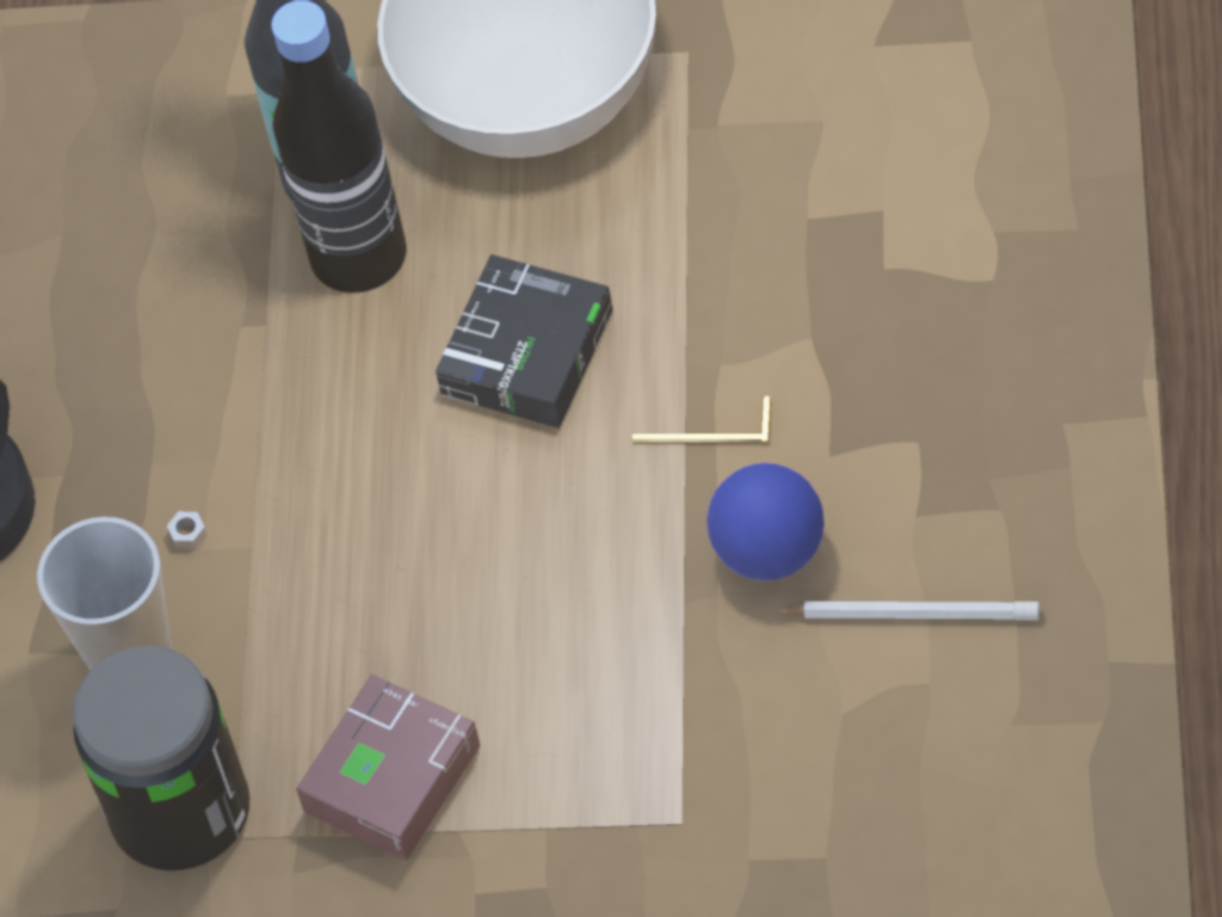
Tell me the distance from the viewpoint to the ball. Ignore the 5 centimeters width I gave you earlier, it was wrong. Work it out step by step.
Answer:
True size ≈ 6.5 cm
Edges: (718, 554), (812, 489)
Size in pixels = √((812 − 718)² + (554 − 489)²) = 114 px
Focal length ≈ 4810 px
Distance = focal length × true size ÷ size in pixels = 4810 × 6.5 ÷ 114 = 274.3 cm
